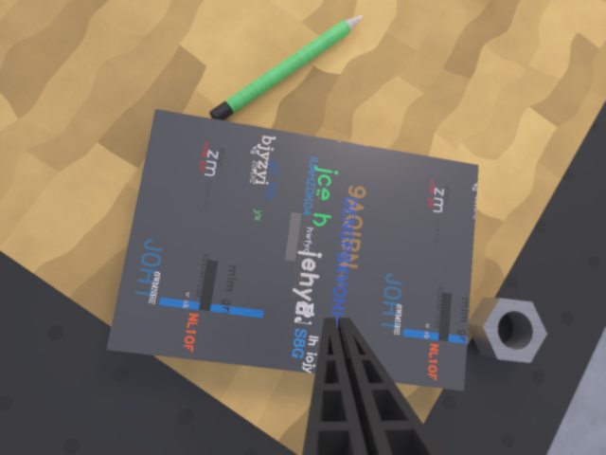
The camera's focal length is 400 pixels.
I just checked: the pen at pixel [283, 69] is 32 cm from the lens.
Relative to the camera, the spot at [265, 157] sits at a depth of 29 cm.
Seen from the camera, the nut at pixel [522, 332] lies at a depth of 31 cm.
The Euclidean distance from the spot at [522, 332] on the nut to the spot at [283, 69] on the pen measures 28 cm.
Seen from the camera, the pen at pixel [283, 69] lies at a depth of 32 cm.
